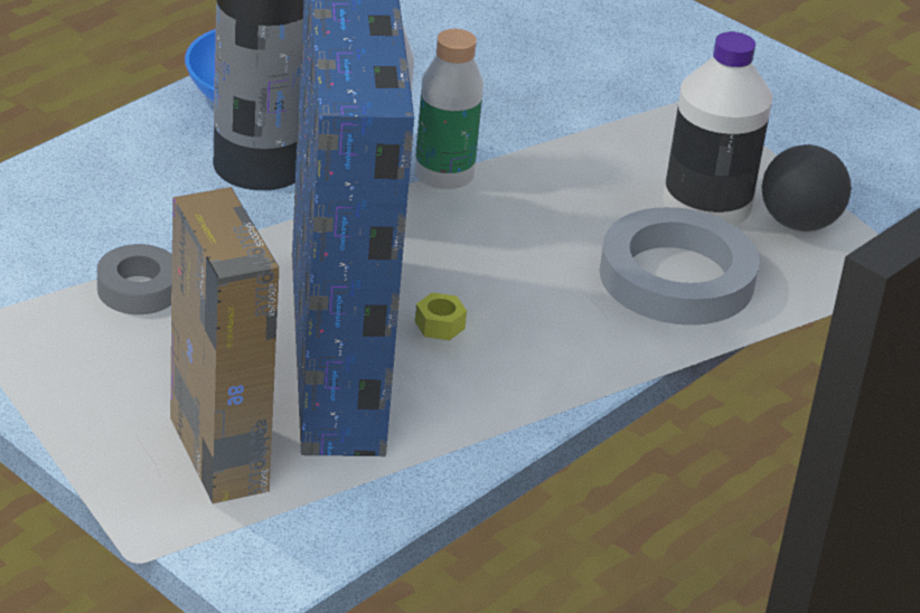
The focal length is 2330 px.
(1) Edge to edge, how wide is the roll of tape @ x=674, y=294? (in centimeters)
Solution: Close to 11 cm.
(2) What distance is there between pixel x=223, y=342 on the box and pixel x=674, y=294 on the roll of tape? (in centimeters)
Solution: That's roughly 40 cm.
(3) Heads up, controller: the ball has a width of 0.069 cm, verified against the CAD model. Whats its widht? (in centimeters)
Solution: 0.069 cm can't be right. It looks like about 7 cm.
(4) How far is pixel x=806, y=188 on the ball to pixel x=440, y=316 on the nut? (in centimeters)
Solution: Around 31 cm.
